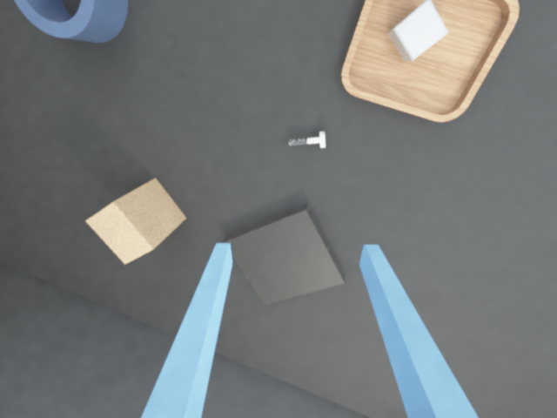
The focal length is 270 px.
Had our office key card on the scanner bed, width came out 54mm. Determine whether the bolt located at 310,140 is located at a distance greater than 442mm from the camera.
no
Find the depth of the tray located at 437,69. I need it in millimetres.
The tray located at 437,69 is at a depth of 276mm.
